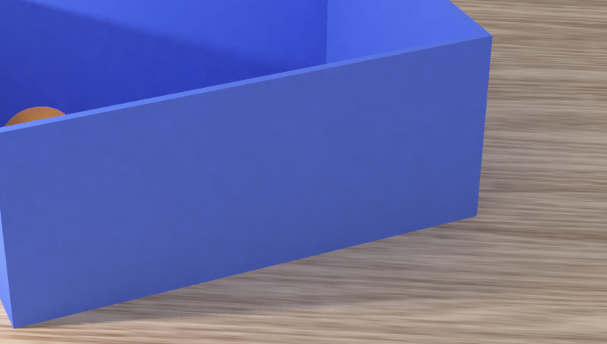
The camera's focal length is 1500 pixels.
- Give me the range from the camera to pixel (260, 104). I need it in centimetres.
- 112.2 cm
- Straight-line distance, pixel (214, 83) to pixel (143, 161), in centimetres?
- 35.6 cm
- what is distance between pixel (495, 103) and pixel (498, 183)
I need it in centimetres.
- 14.6 cm
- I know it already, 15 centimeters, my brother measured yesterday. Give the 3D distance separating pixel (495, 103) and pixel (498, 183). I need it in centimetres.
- 15 cm
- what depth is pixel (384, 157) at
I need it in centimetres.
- 122.9 cm
